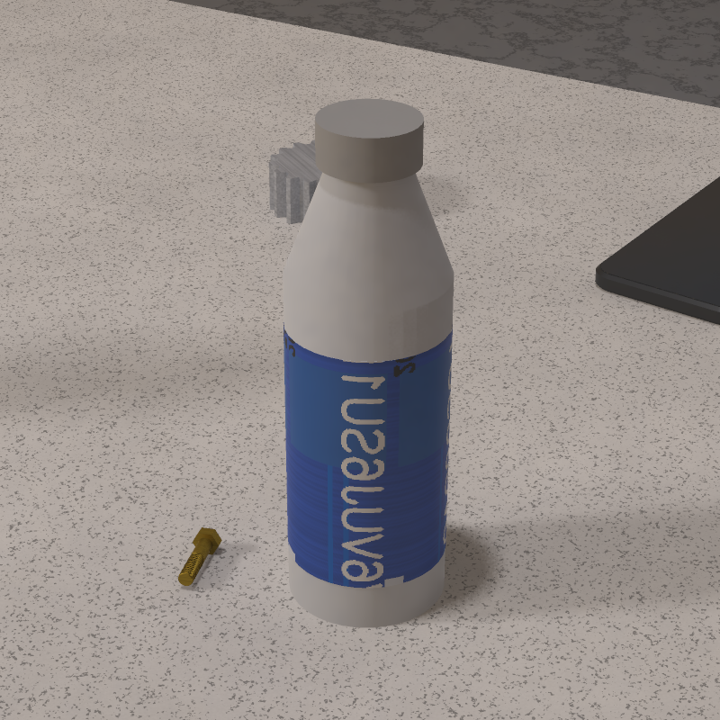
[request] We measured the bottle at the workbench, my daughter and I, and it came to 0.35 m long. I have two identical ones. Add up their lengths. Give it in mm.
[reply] 700 mm
